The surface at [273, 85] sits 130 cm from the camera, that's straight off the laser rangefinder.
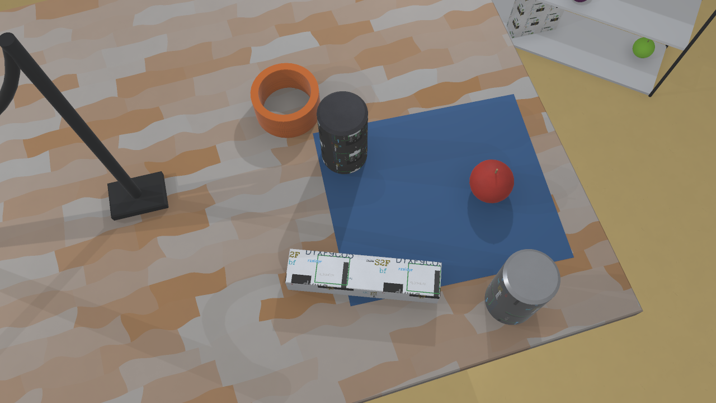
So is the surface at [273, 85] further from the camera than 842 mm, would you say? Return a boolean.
true
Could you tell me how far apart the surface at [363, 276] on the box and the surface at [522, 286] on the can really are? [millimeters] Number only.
278
